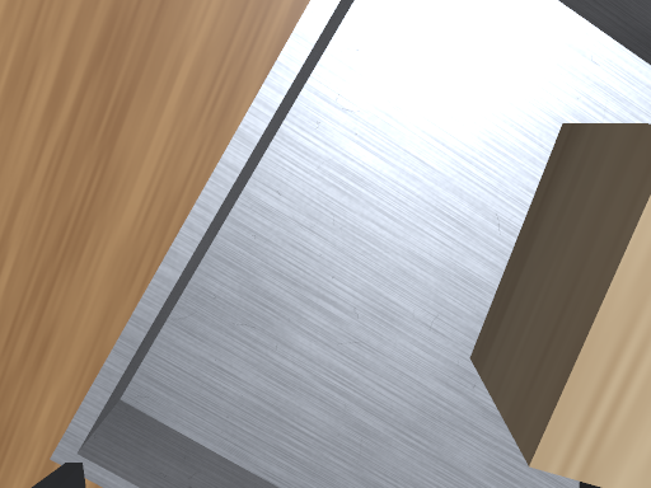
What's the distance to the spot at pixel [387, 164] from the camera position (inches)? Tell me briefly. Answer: 3.9 inches or so.
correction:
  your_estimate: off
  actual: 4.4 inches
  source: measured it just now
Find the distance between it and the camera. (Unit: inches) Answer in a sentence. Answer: That's 4.4 inches.
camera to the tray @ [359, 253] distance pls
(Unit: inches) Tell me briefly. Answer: Depth: 4.6 inches.
